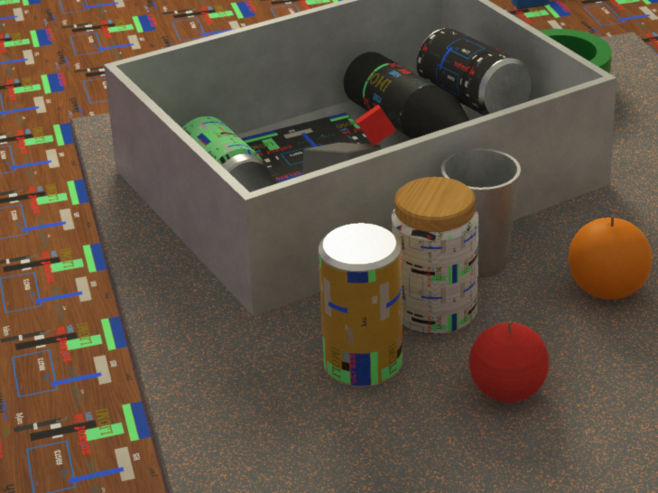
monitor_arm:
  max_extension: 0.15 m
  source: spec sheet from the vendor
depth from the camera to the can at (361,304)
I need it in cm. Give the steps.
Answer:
Real size: about 13.3 cm
Edges: (359, 224), (361, 386)
Apparent size = sqrt((361 - 359)^2 + (386 - 224)^2) = 162 px
Focal length: about 1570 px
Depth = focal length * real size / apparent size = 1570 * 13.3 / 162 = 128.9 cm
